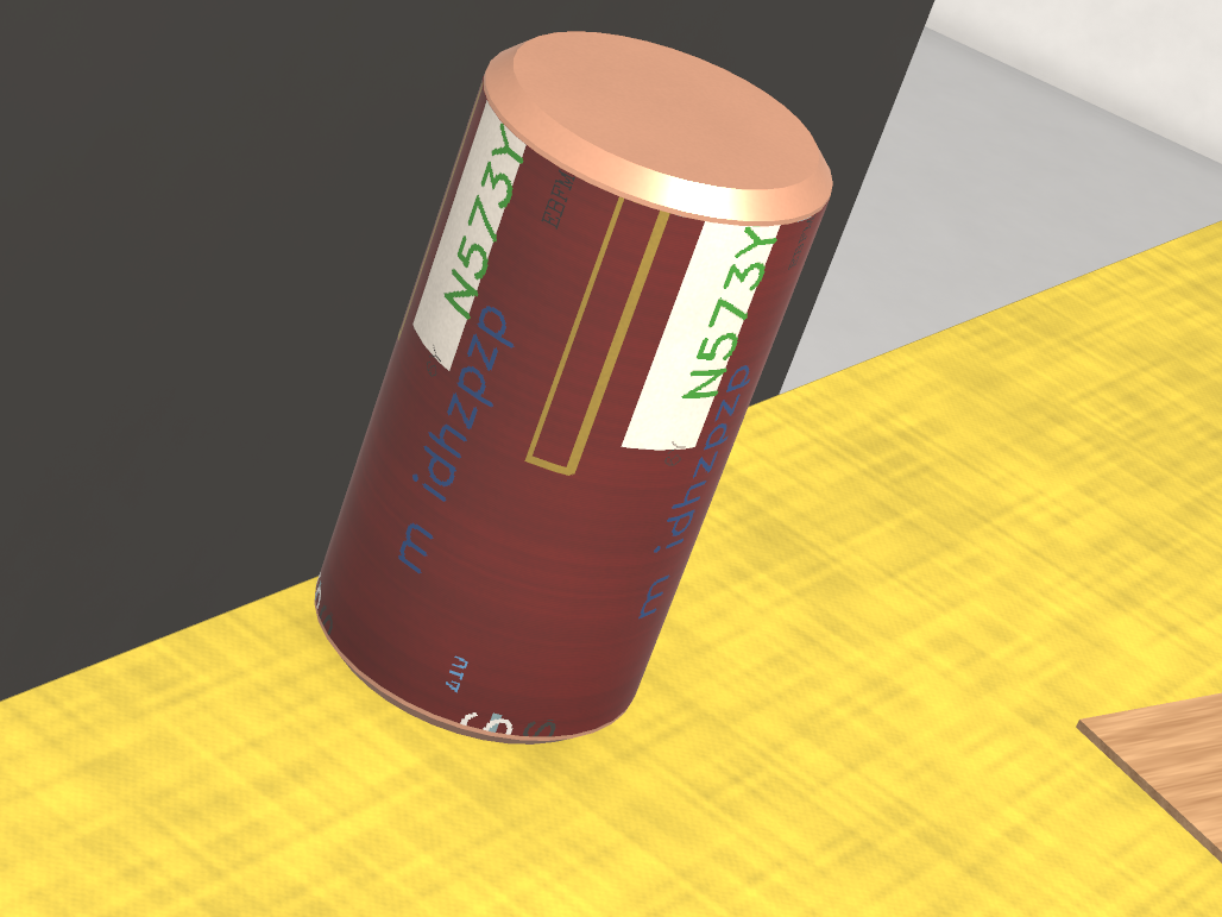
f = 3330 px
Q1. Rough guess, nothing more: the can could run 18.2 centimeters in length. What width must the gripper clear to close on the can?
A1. 6.4 centimeters

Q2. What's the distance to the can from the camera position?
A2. 58.9 centimeters

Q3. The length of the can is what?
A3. 13.4 centimeters

